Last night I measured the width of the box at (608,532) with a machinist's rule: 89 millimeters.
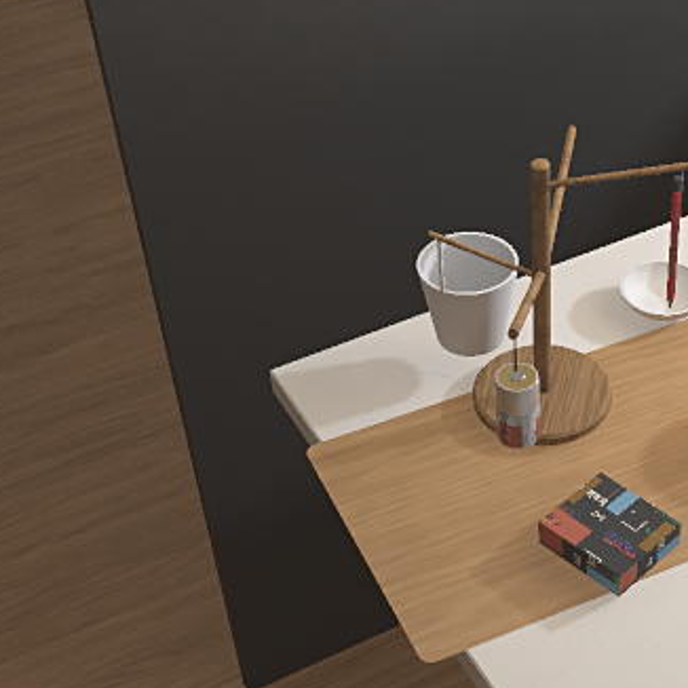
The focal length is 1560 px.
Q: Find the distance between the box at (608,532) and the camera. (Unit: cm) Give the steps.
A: Real size = 8.9 cm, as given
Endpoints: (565, 502), (655, 564)
Size in pixels = √((655 - 565)² + (564 - 502)²) = 109 px
Depth = focal length × real size / size in pixels = 1560 × 8.9 / 109 = 127.4 cm
